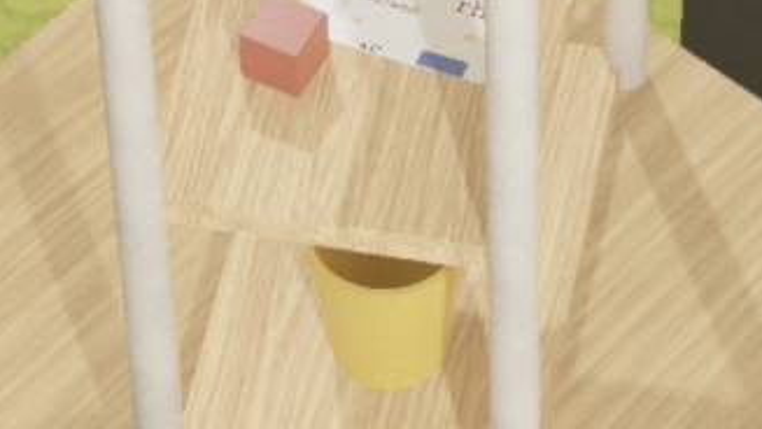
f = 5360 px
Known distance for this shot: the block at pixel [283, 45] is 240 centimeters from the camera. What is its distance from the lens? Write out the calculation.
Depth = 240.0 cm, as given
So the depth is 240.0 cm.
